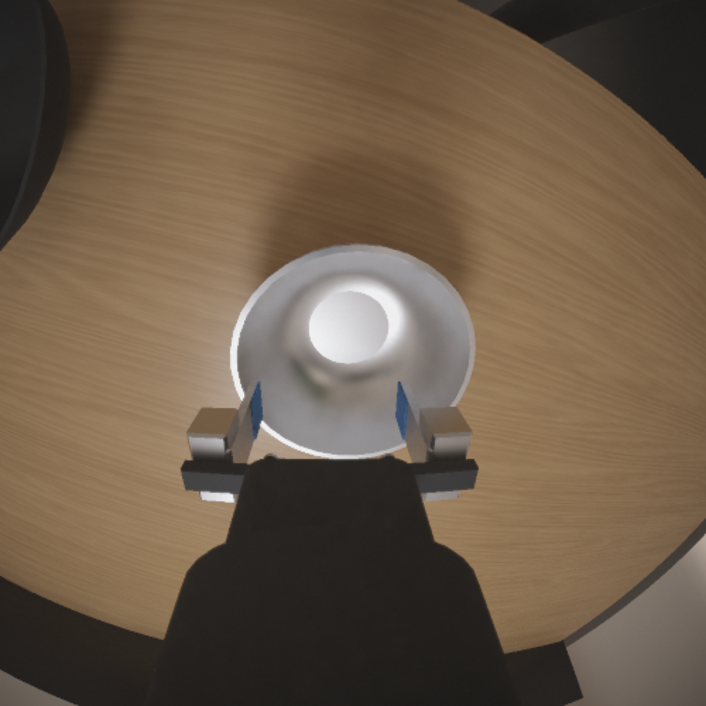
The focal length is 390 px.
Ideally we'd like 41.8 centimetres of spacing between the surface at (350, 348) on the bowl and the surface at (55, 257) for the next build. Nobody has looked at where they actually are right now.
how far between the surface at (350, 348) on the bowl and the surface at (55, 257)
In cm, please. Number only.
20.3
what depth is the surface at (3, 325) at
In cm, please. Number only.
21
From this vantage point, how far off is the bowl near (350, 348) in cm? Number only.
23.7
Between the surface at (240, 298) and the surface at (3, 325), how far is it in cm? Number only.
20
